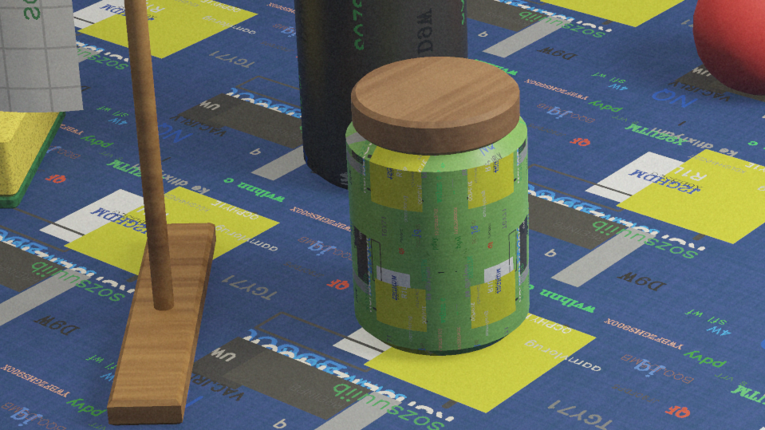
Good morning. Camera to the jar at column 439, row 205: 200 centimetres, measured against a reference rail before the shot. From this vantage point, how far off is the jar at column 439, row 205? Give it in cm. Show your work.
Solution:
Distance = 200.0 cm (from the question)
No estimate is needed, so the answer is 200.0 cm.
